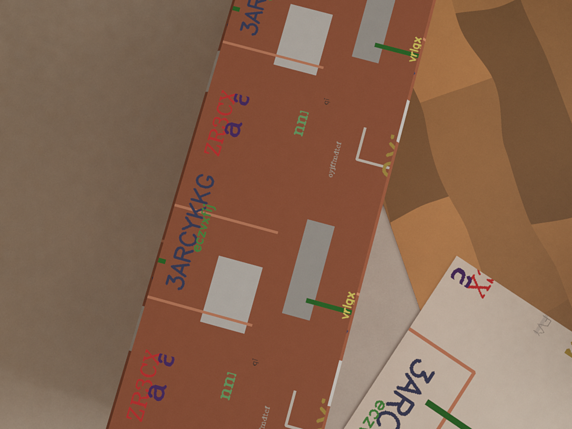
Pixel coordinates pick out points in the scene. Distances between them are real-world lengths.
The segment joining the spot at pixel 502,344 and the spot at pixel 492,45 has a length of 133 mm.
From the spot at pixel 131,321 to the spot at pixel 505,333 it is 161 mm.
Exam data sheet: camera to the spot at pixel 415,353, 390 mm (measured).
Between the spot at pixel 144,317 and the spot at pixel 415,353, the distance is 185 mm.
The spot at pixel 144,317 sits 233 mm from the camera.
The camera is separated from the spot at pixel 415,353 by 390 mm.
